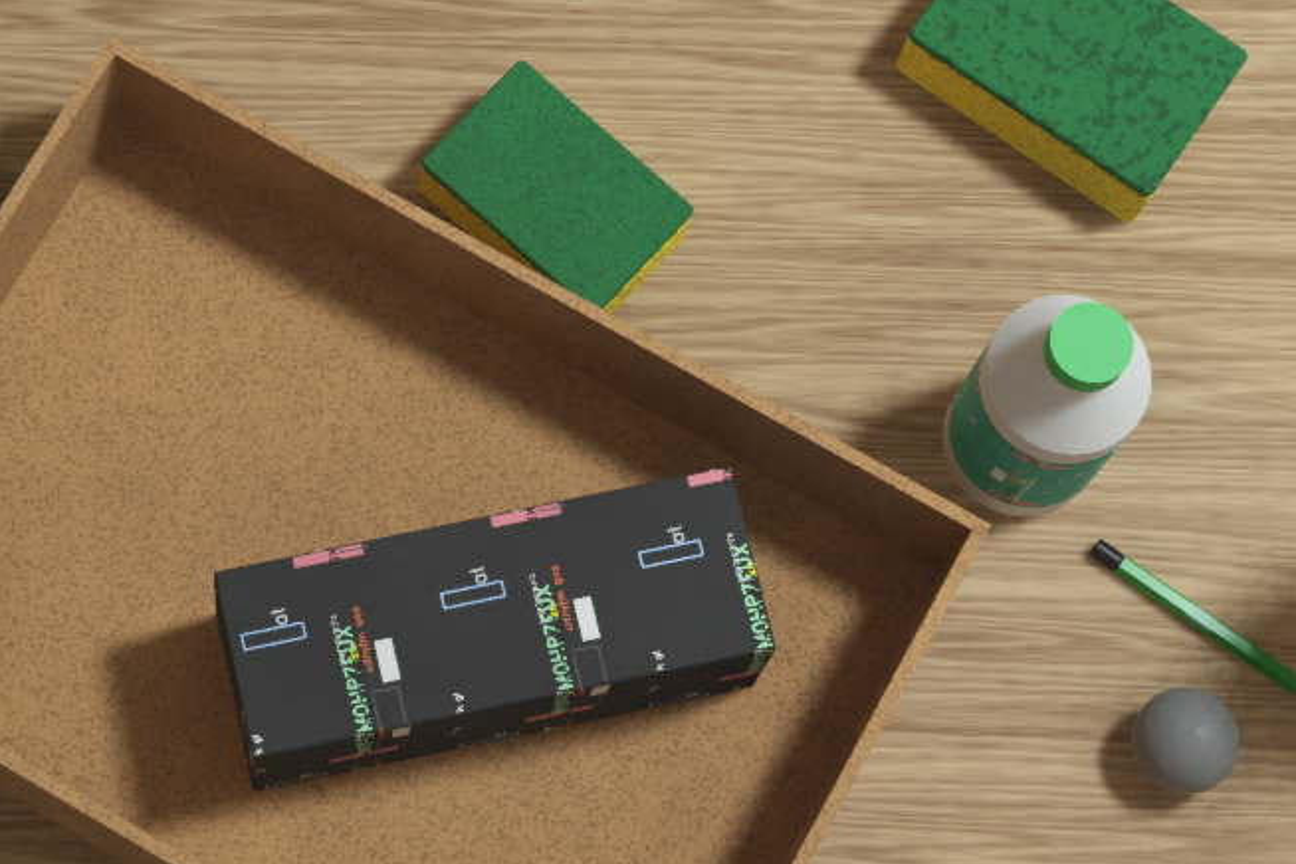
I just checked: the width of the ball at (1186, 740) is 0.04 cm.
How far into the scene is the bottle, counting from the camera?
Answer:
1.4 meters.
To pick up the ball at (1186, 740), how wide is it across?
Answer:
I think there's been a mix-up: it looks like 0.04 meters, not 0.04 cm.
